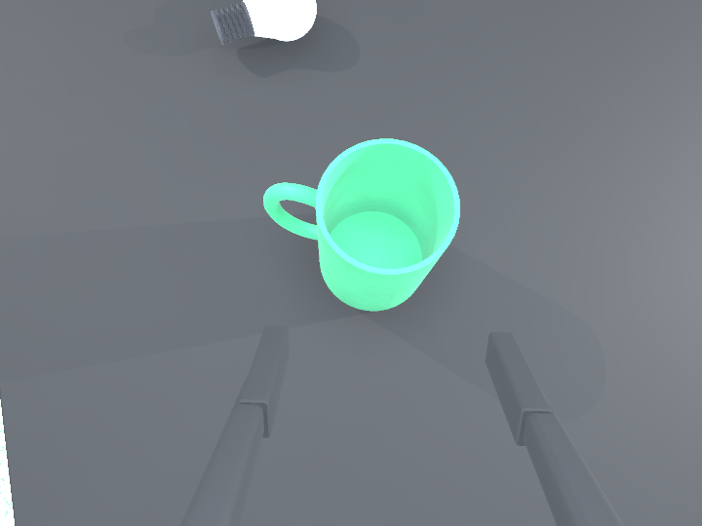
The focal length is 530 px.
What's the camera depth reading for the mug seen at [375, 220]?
~0.392 metres
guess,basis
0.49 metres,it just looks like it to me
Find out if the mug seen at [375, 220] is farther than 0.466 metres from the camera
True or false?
false
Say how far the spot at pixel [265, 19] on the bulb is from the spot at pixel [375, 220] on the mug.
~0.173 metres
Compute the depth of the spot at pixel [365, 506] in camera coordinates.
~0.345 metres
